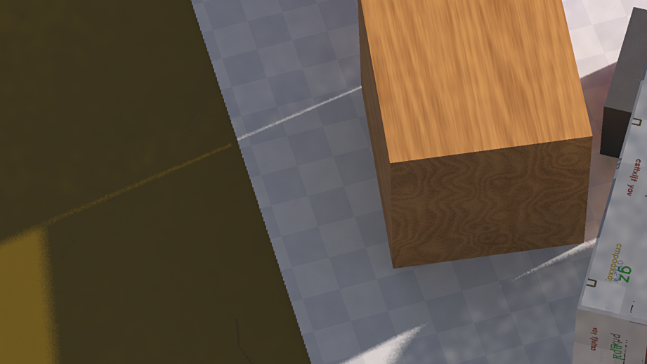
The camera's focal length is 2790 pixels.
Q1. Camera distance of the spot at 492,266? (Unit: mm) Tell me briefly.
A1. The depth is 914mm.

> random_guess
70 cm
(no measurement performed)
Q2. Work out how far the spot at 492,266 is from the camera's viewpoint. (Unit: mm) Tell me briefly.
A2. Approximately 914mm.

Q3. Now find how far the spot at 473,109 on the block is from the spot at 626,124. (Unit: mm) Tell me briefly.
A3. It comes to 70mm.

